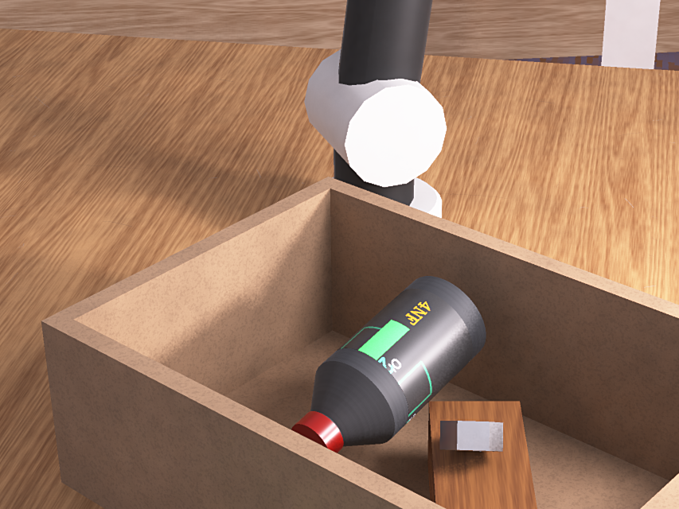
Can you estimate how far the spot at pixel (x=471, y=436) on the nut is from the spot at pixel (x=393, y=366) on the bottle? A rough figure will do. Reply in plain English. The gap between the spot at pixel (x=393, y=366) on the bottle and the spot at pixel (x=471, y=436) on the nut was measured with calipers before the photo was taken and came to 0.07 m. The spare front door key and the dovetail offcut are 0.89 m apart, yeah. 0.07 m
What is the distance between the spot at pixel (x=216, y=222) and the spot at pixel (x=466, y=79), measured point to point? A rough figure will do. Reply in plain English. I get 0.4 m.
